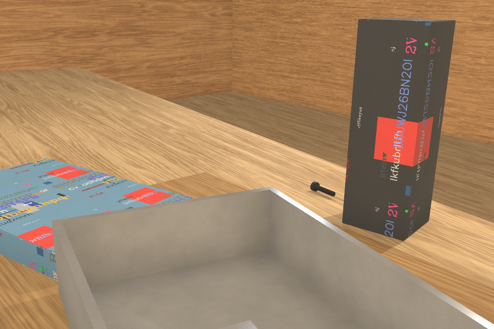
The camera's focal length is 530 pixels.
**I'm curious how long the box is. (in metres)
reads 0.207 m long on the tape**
0.207

